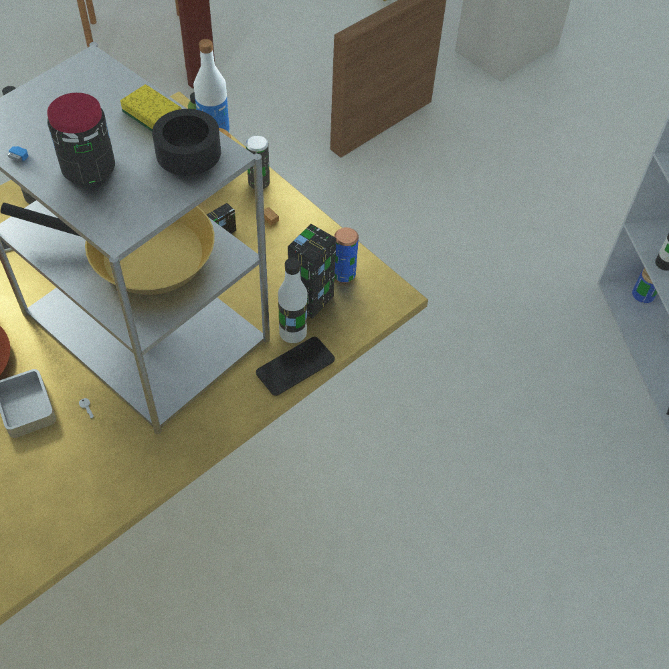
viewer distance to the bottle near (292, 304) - 186 centimeters.
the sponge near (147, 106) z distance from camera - 157 centimeters.
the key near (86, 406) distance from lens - 186 centimeters.
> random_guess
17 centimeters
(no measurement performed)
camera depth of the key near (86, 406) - 186 centimeters.
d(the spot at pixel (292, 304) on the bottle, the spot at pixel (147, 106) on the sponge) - 50 centimeters.
